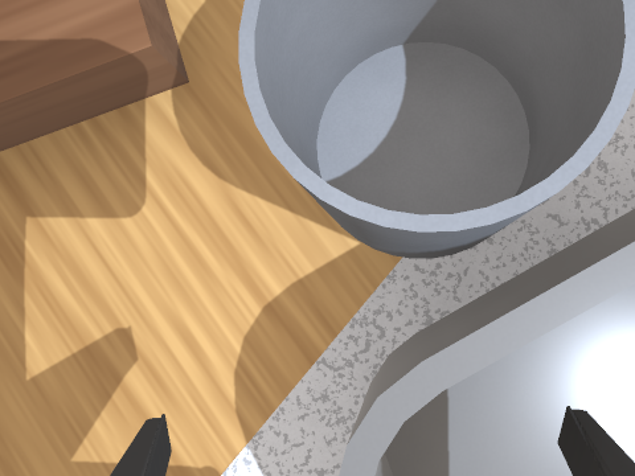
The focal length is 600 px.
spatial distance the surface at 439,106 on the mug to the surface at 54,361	6 in
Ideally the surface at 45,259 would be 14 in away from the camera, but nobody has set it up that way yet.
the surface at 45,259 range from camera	8 in
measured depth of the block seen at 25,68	7 in
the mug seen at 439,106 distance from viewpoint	7 in
